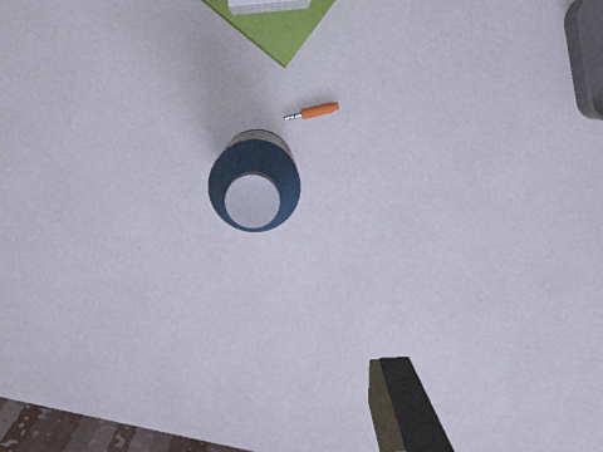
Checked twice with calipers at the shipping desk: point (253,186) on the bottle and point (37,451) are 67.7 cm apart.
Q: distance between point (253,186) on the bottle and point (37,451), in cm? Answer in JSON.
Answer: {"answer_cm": 67.7}
